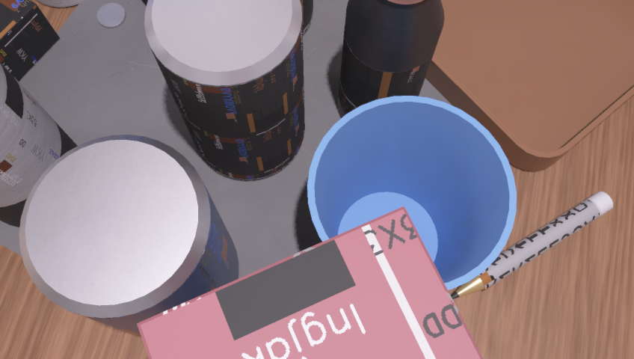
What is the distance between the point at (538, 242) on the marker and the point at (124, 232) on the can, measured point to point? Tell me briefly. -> Approximately 22.1 centimetres.
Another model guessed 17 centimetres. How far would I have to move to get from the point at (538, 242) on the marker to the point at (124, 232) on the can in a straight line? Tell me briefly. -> Close to 22.1 centimetres.
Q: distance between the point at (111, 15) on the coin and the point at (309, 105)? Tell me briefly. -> About 14.1 centimetres apart.
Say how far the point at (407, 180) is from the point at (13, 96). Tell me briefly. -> Estimated: 19.8 centimetres.
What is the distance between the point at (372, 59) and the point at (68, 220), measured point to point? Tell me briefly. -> Around 14.9 centimetres.
